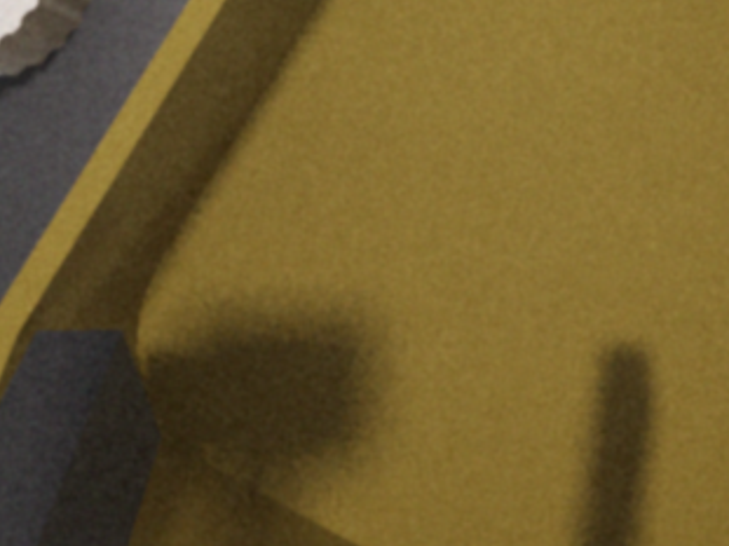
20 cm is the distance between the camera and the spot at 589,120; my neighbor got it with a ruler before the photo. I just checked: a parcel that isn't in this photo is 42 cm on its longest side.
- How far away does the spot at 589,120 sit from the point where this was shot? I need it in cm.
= 20
